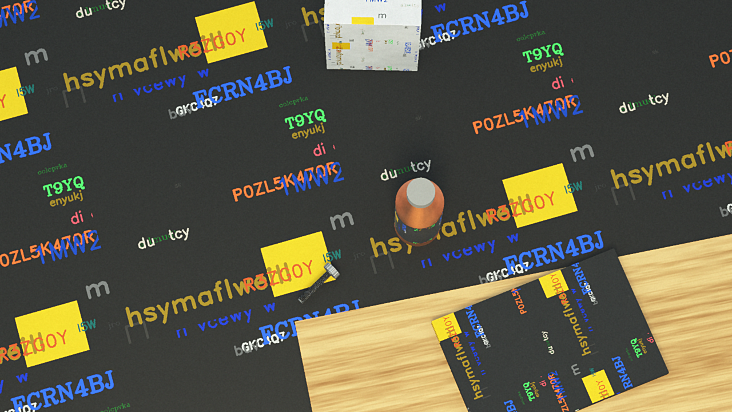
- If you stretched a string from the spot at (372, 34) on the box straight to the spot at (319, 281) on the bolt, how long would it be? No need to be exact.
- Approximately 0.3 m.
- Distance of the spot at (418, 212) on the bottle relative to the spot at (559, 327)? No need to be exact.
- Approximately 0.2 m.
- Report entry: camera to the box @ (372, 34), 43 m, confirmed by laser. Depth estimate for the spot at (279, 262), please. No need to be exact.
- Approximately 2.2 m.
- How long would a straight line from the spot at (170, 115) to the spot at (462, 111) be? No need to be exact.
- Approximately 0.3 m.
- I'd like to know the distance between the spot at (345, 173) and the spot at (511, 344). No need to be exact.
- Approximately 0.3 m.
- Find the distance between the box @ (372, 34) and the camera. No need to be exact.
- I think there's been a mix-up: it looks like 2.1 m, not 43 m.
